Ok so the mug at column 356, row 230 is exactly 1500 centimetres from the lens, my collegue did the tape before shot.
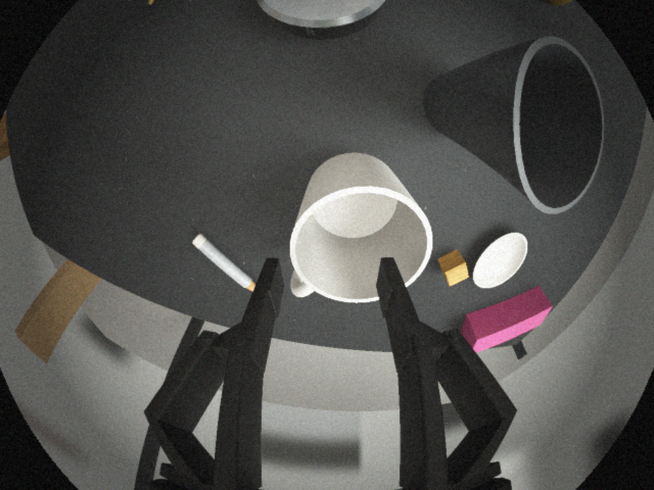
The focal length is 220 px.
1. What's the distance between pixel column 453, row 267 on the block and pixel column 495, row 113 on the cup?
17 centimetres
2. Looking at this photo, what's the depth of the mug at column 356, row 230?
I think there's been a mix-up: it looks like 20 centimetres, not 1500 centimetres.
